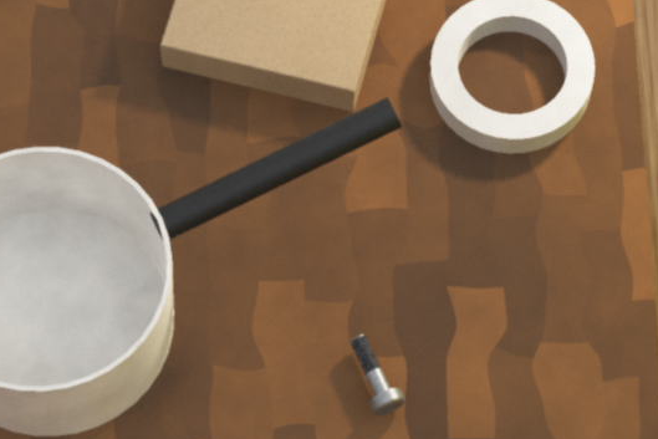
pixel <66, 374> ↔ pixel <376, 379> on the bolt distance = 21 cm
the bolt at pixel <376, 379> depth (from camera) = 193 cm
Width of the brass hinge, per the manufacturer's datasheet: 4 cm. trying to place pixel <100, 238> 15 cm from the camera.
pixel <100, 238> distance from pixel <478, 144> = 27 cm
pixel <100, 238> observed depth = 199 cm
